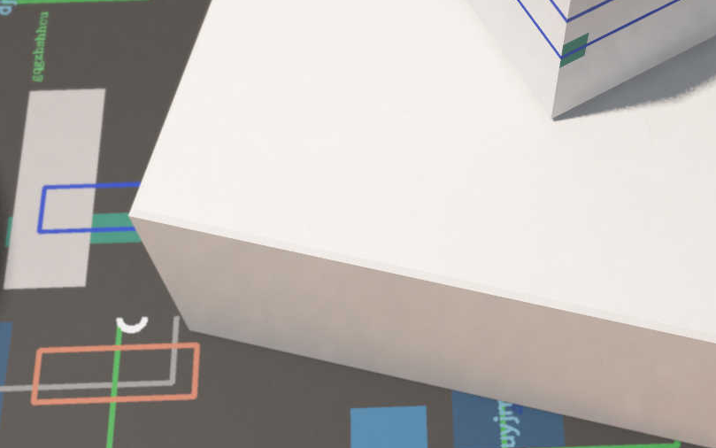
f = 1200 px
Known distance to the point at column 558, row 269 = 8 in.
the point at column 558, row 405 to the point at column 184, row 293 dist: 3 in.
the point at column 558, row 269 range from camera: 8 in.
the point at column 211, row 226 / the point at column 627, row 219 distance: 3 in.
